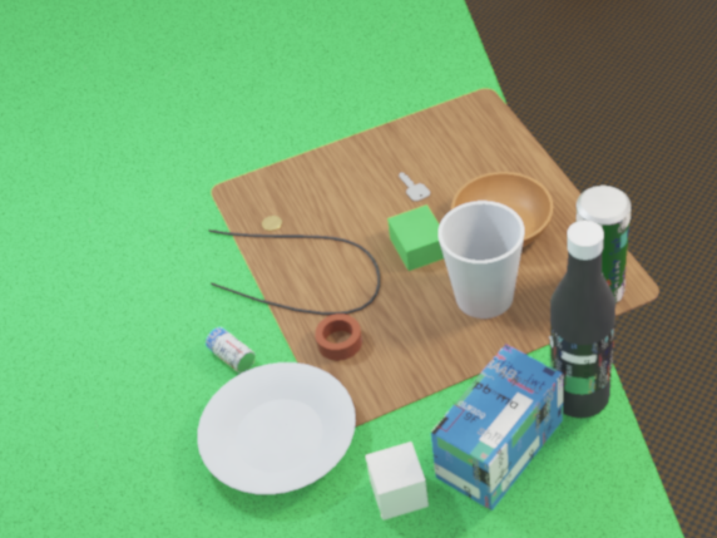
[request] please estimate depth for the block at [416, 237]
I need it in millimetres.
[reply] 1351 millimeters.
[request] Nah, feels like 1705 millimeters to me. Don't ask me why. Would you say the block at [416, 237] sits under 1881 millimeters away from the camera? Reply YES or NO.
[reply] YES.
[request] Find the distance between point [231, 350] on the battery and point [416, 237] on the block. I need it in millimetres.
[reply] 236 millimeters.
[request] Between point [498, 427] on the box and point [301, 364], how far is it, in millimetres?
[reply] 238 millimeters.
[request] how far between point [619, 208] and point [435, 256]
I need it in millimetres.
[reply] 236 millimeters.
